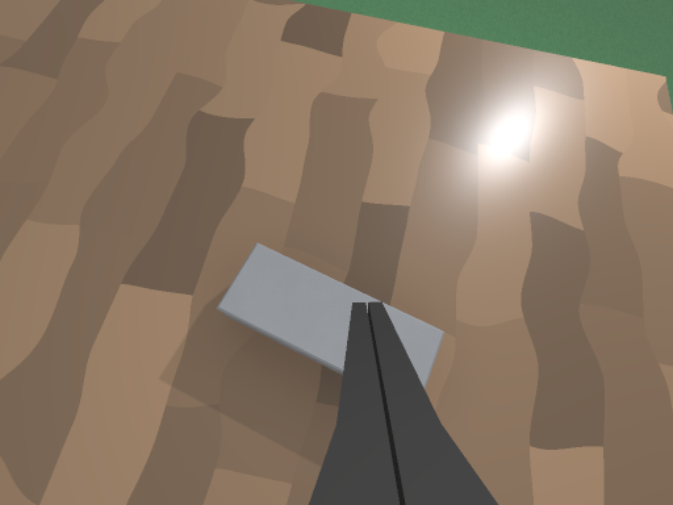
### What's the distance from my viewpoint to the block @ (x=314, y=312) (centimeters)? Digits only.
17.5

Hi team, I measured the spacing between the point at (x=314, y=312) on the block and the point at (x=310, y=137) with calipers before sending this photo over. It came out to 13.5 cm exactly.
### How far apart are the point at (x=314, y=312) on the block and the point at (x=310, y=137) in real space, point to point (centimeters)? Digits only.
13.5

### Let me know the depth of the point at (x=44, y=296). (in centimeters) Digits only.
19.5

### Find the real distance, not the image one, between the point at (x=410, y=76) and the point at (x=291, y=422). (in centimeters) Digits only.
26.3

